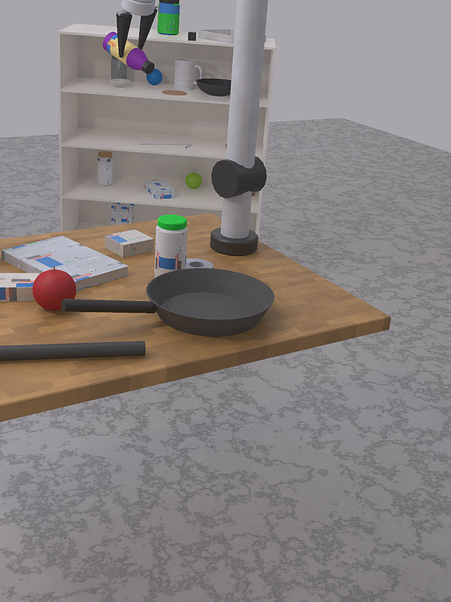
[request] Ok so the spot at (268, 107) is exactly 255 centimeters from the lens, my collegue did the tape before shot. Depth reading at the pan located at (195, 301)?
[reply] 127 centimeters
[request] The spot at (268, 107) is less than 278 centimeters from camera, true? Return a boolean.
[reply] True
